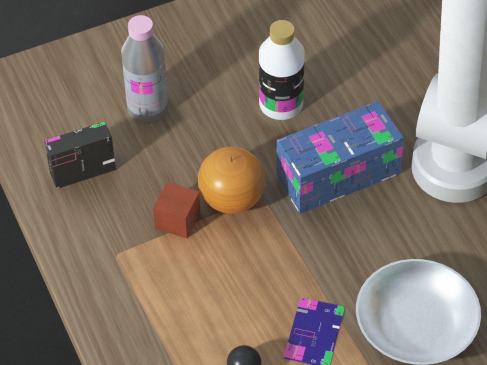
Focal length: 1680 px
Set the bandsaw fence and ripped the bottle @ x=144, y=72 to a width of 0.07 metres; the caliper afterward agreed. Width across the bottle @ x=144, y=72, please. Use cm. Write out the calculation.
Real span = 7.0 cm (as stated)
Answer: 7.0 cm
